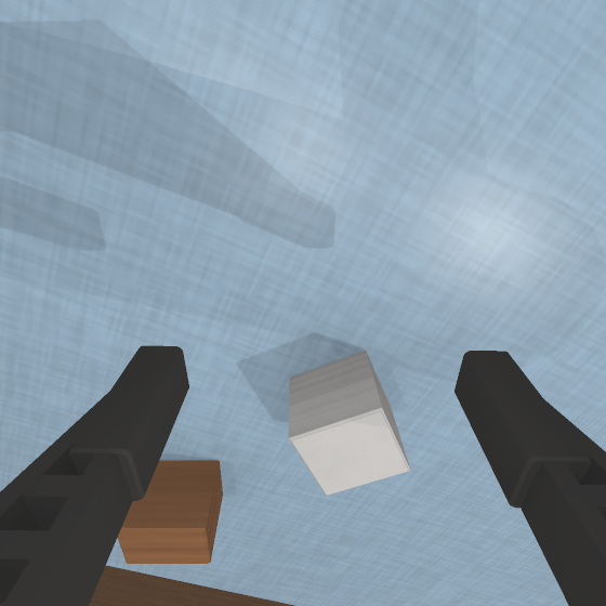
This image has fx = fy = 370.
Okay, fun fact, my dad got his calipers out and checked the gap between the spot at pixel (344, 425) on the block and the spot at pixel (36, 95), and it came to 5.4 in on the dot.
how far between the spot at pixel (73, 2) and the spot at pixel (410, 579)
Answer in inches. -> 12.5 in
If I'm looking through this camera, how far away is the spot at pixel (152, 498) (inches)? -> 6.4 in
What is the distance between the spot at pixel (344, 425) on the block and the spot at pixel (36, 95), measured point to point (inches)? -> 5.4 in
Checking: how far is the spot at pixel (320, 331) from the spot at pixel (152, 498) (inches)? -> 4.1 in
